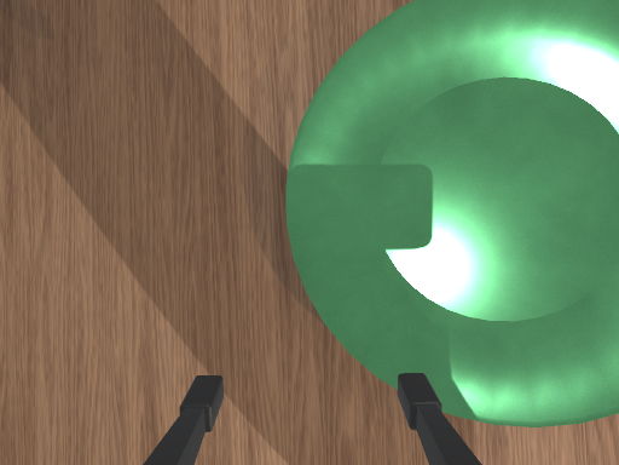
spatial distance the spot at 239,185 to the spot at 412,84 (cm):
11.5
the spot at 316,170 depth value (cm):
22
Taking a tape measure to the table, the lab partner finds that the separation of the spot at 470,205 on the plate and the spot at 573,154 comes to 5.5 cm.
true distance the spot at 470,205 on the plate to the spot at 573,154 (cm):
5.5
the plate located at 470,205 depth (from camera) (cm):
21.2
